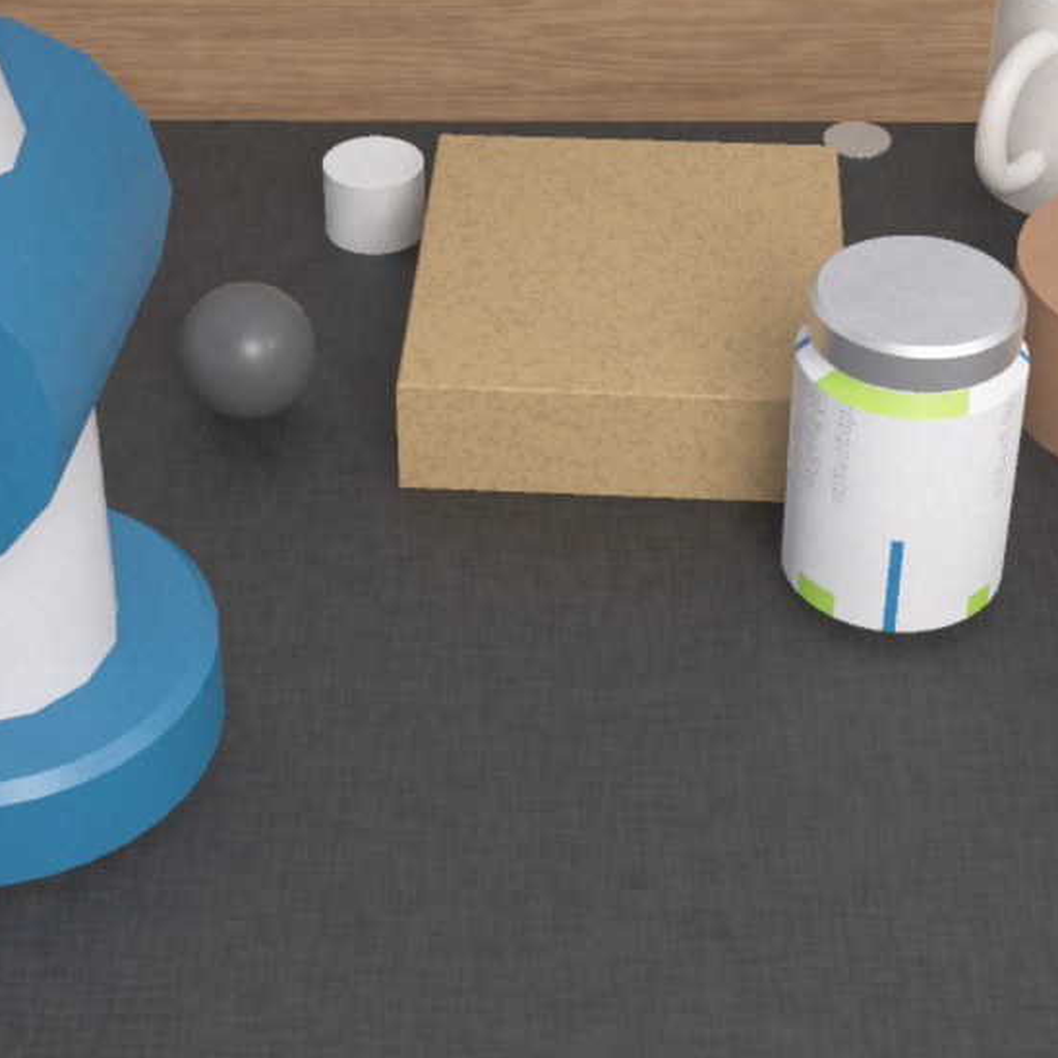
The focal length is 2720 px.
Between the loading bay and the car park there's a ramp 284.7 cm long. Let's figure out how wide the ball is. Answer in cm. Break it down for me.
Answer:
Distance ~ 82.8 cm
Opposite edges: (176, 351), (314, 351)
Span in pixels = 314 - 176 = 138 px
Real span = distance * span in pixels / focal length = 82.8 * 138 / 2720 = 4.2 cm
